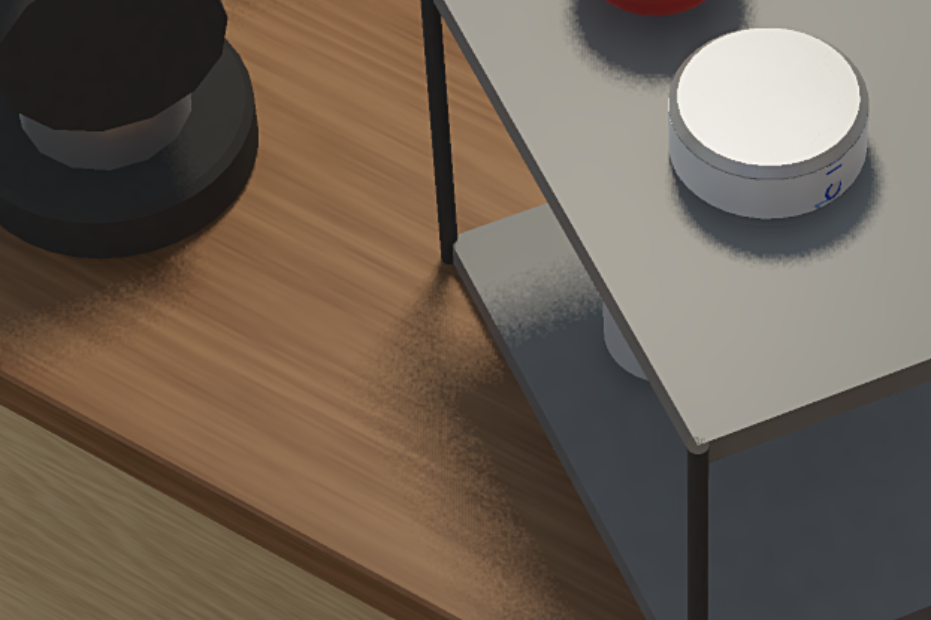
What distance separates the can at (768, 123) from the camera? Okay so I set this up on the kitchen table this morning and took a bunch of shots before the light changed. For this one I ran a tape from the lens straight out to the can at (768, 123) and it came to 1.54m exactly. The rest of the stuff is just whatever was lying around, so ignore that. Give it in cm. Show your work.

Distance from the camera = 154.0 cm (your figure)
There's nothing to calculate: the depth is 154.0 cm.
